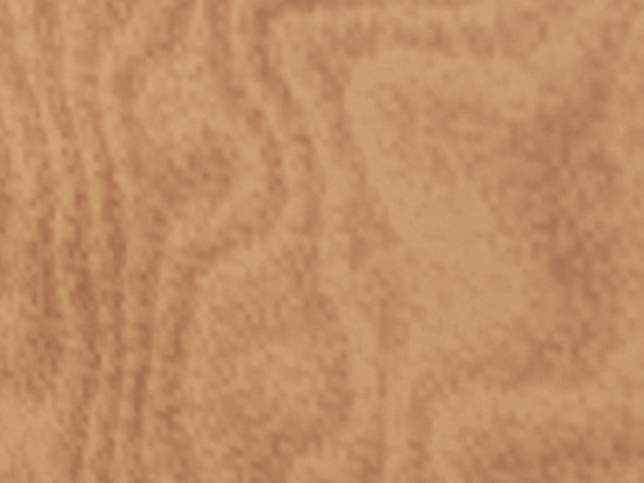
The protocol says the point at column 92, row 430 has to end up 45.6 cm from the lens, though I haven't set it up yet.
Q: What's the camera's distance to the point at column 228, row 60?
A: Approximately 33.6 cm
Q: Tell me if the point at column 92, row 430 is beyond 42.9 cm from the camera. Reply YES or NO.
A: NO
